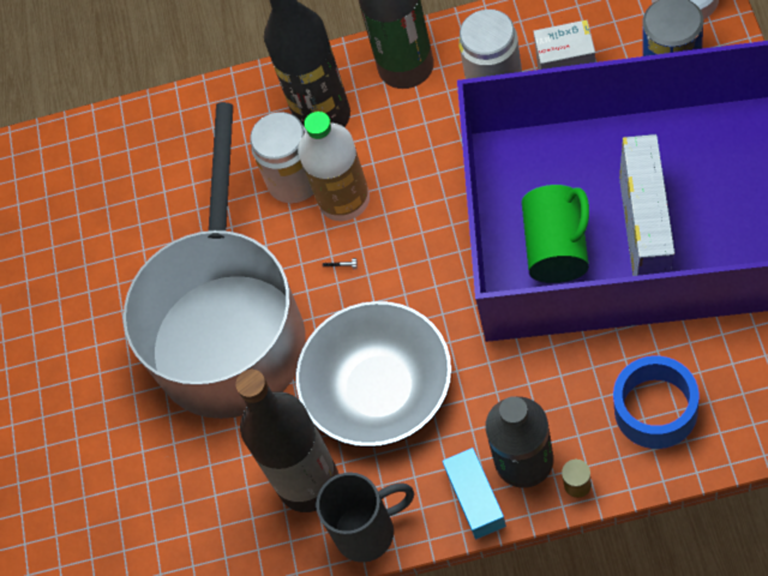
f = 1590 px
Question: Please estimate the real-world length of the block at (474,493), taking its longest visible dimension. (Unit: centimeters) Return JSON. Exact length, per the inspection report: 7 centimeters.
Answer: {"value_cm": 7}

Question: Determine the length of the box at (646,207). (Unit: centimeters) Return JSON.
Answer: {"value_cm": 12}

